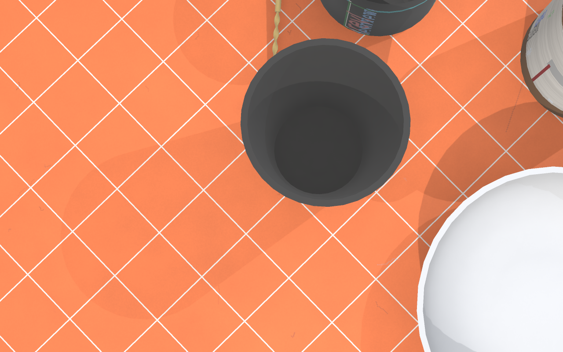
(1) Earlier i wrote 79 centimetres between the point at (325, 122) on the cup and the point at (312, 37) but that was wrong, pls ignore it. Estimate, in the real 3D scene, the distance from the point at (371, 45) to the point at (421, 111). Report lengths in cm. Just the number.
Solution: 4.4
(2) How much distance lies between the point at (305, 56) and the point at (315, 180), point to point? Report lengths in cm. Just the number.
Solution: 10.3
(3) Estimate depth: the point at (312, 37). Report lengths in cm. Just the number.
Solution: 64.4
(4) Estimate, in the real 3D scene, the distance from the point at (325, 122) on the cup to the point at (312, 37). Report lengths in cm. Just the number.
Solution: 4.7
